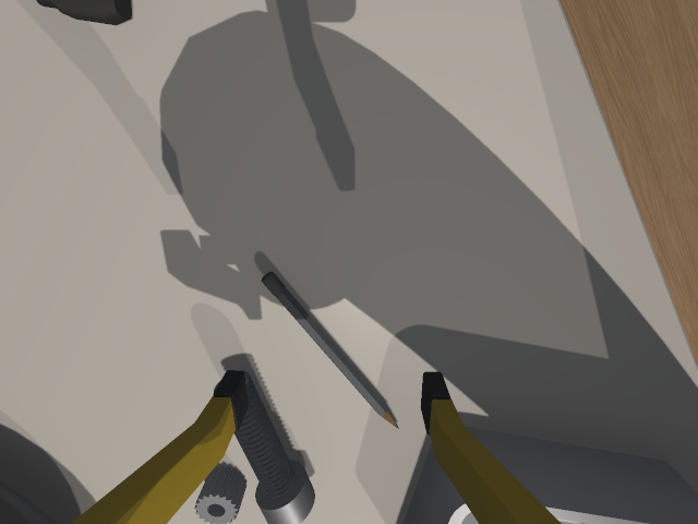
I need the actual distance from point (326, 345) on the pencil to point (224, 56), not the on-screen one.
14.2cm
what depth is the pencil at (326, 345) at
18.5cm
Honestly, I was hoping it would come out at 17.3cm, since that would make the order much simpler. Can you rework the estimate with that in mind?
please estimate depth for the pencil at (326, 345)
18.5cm
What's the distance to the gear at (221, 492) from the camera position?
20.8cm
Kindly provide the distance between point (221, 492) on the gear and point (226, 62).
23.1cm
